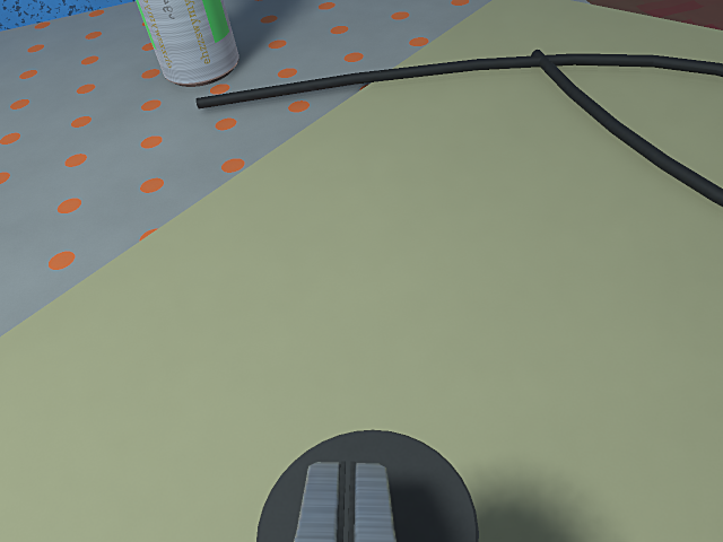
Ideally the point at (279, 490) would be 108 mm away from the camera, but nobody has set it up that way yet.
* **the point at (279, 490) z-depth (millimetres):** 141
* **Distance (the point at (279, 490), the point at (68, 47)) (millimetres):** 478
